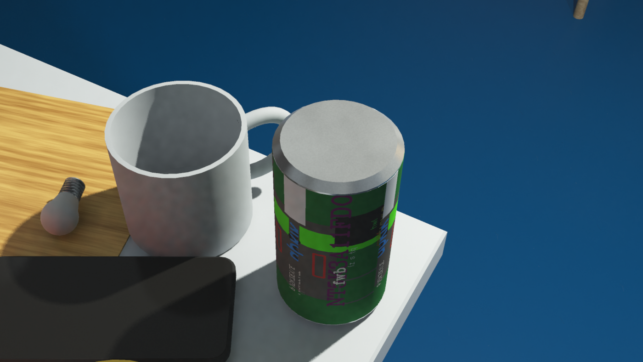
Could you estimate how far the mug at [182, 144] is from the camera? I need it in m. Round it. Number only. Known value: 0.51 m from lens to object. 0.51
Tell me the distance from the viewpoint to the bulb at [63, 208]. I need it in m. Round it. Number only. 0.48
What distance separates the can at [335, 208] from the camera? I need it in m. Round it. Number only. 0.37
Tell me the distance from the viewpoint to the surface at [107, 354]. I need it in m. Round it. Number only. 0.42
